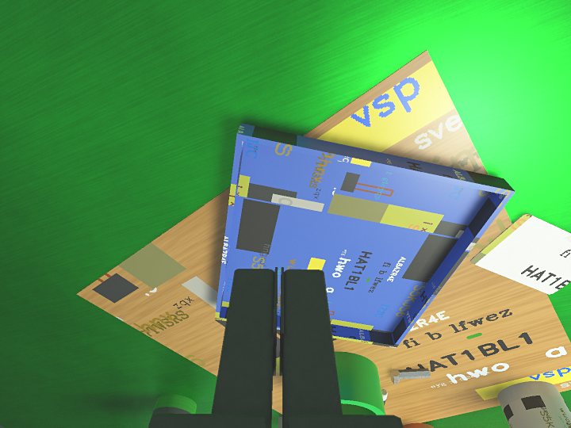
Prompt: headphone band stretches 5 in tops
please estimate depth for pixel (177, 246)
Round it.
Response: Maybe 10 in.

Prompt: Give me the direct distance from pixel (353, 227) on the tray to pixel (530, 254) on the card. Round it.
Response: roughly 5 in

